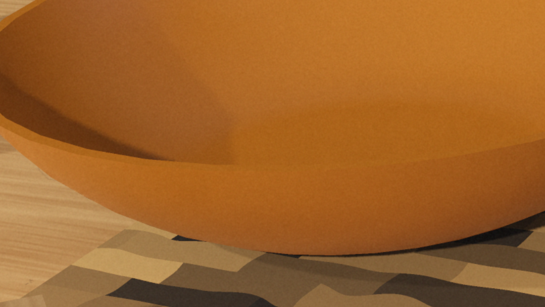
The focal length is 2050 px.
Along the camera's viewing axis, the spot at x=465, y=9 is 20.1 inches out.
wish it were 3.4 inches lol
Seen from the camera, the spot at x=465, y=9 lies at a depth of 20.1 inches.
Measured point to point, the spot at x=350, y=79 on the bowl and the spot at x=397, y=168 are 5.5 inches apart.
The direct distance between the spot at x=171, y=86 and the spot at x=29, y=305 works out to 5.9 inches.
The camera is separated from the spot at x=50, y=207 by 18.3 inches.
